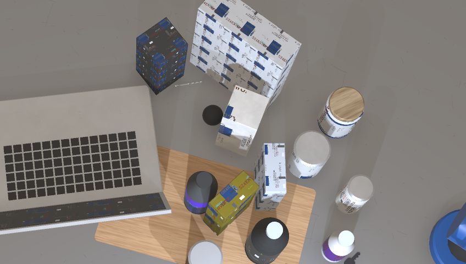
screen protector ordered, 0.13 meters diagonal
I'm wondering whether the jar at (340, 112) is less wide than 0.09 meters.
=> Yes.
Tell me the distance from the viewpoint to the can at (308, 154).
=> 2.1 meters.
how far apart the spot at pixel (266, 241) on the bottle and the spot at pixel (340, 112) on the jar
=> 0.31 meters.
